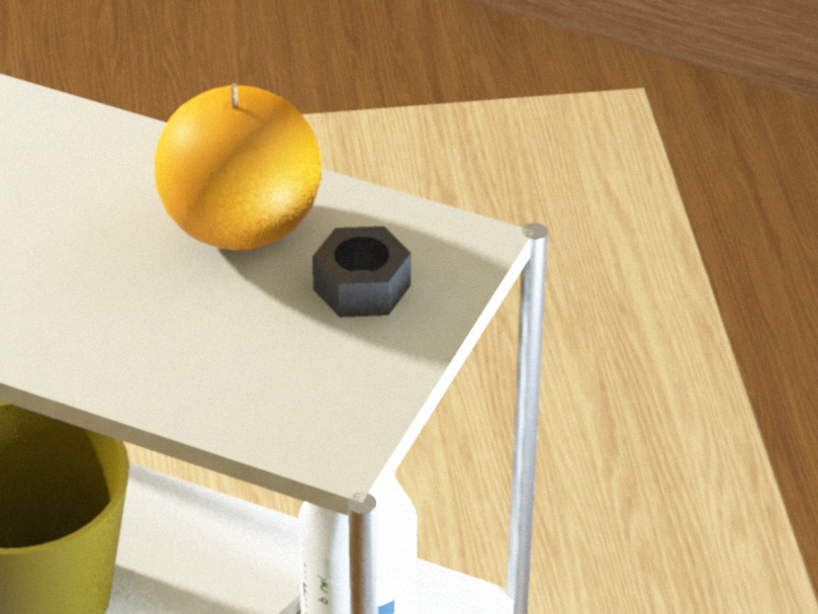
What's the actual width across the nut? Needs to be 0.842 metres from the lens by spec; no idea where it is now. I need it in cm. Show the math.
Depth ≈ 95.5 cm
Endpoints: (312, 273), (409, 270)
Apparent size = √((409 - 312)² + (273 - 270)²) = 97 px
Focal length ≈ 2550 px
True size = depth × apparent size / focal length = 95.5 × 97 / 2550 = 3.6 cm
